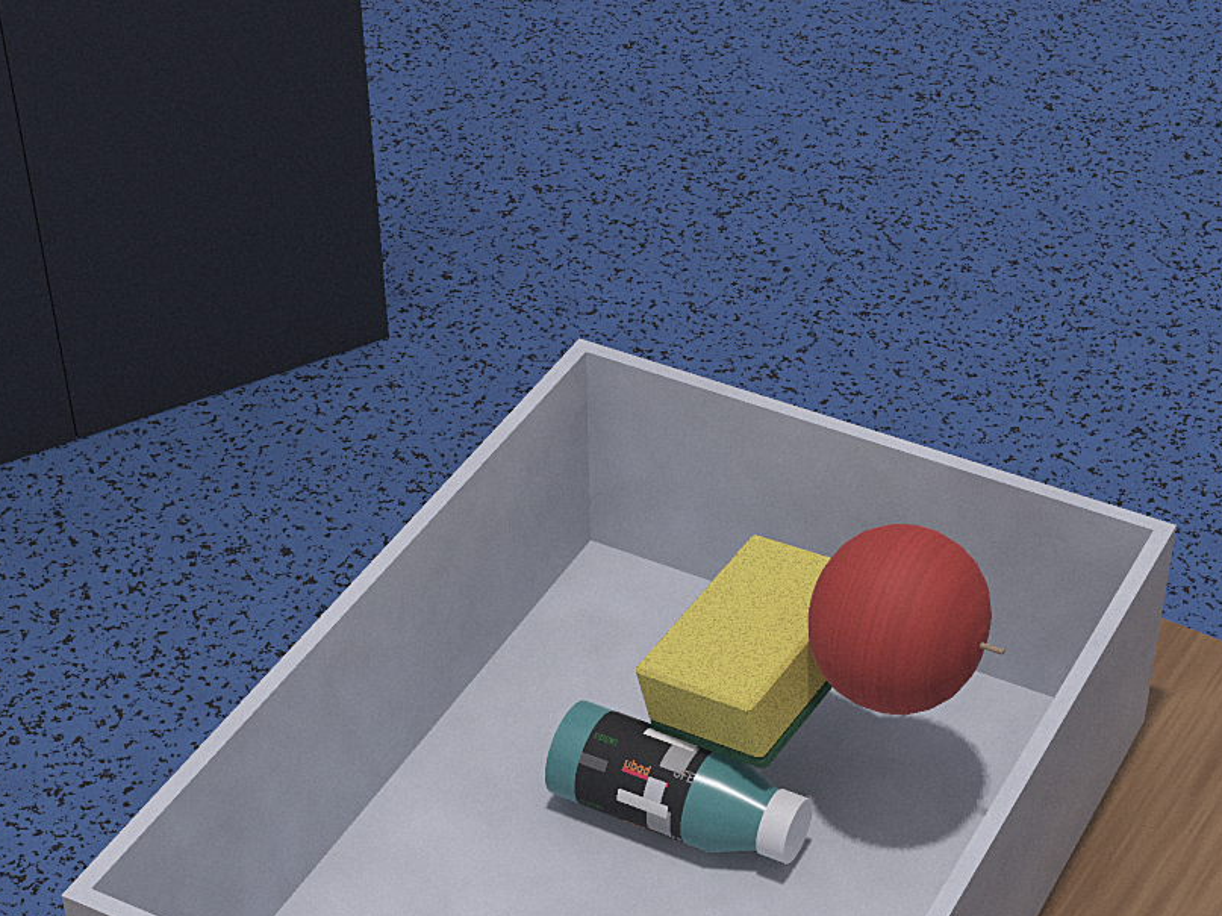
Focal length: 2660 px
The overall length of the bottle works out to 11.9 cm.
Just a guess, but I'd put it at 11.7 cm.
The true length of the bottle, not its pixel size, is 11.9 cm.
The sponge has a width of 9.2 cm.
